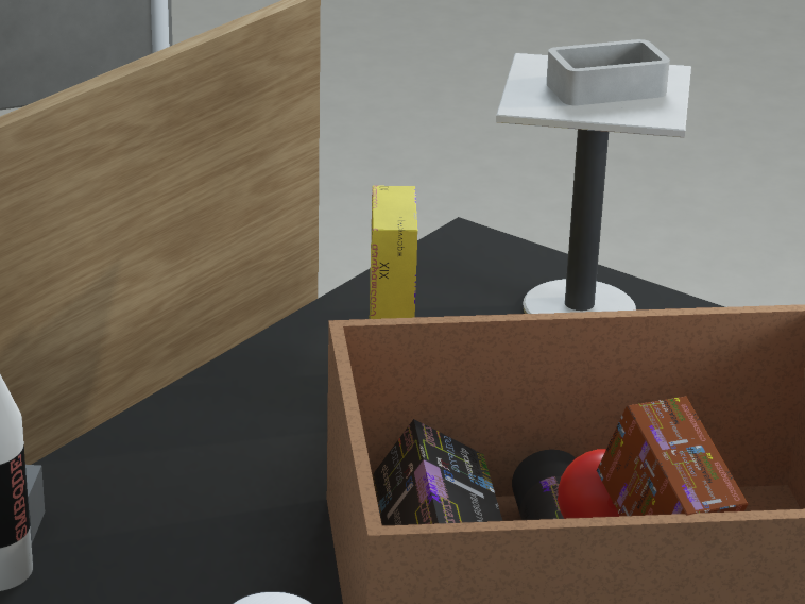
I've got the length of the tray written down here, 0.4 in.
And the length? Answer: That 0.4 in doesn't fit this picture. I'd estimate 0.4 feet.
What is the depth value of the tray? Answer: roughly 6 feet
